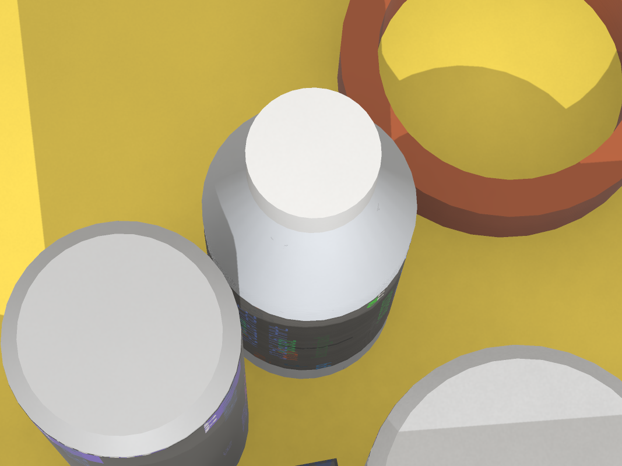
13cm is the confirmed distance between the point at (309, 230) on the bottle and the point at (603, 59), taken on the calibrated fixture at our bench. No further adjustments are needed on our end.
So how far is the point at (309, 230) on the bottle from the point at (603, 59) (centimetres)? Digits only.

13

